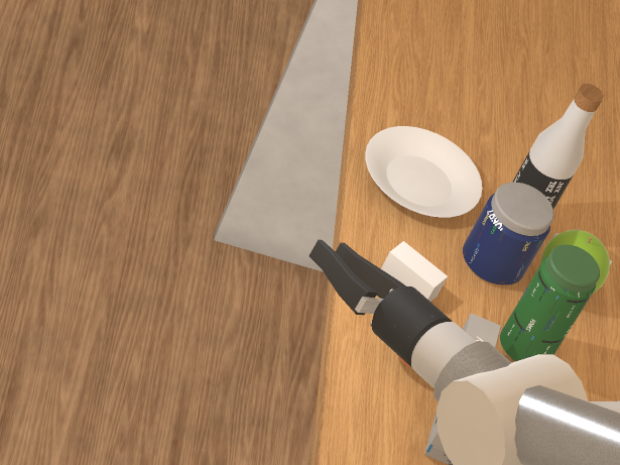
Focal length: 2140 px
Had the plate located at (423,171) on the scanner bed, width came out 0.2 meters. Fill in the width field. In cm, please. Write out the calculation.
Real size ≈ 20.0 cm, as given
No estimate is needed, so the answer is 20.0 cm.
